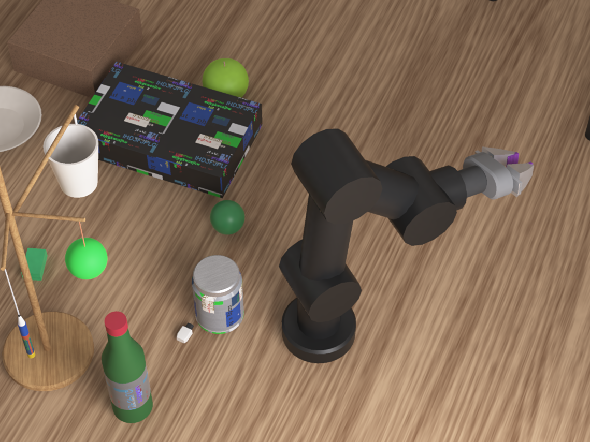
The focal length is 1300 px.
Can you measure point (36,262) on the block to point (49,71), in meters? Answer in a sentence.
It comes to 0.41m.

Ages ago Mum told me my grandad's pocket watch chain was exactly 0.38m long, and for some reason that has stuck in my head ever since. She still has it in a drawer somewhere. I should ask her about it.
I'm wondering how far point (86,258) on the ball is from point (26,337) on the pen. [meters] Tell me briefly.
Roughly 0.14m in a straight line.

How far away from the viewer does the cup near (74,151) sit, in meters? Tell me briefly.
Somewhere near 1.81m.

